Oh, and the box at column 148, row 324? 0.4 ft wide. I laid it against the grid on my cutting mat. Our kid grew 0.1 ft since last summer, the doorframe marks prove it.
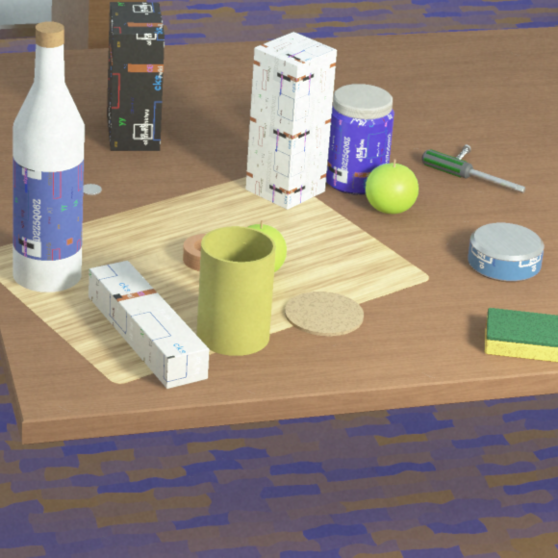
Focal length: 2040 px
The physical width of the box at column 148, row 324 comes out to 0.4 ft.
